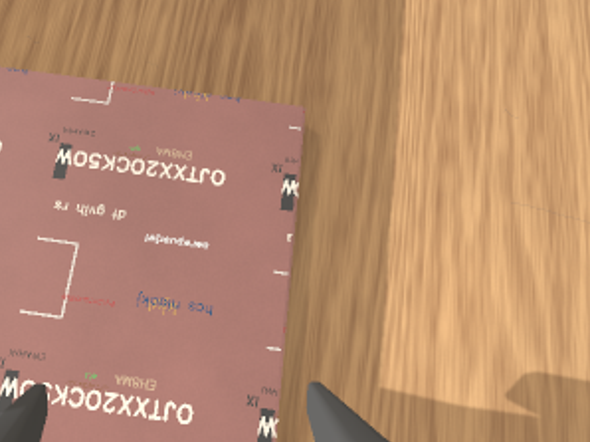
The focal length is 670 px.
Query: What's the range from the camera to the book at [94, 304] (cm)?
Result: 19.7 cm
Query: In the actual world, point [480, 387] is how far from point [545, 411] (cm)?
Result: 2 cm
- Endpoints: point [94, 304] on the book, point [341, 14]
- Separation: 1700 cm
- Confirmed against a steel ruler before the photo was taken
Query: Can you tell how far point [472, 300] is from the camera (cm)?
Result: 23 cm
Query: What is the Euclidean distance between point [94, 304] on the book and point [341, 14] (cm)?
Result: I think there's been a mix-up: it looks like 14.8 cm, not 1700 cm.
